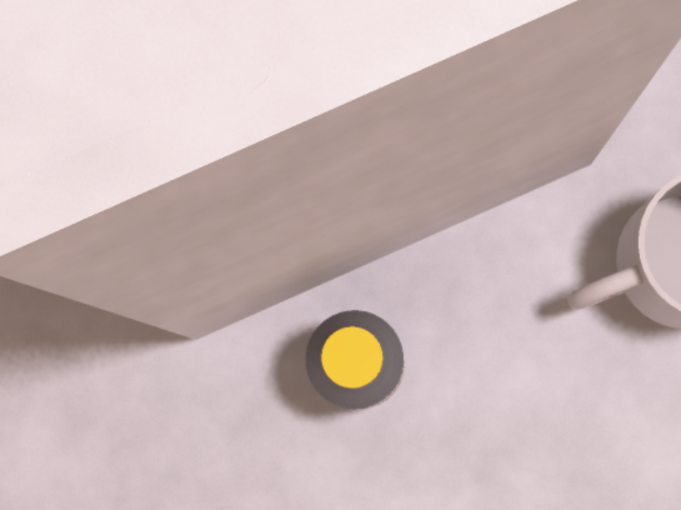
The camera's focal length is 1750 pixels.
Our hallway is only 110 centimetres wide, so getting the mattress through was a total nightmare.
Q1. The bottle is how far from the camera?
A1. 86.6 centimetres.

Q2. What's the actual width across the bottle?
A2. 5 centimetres.

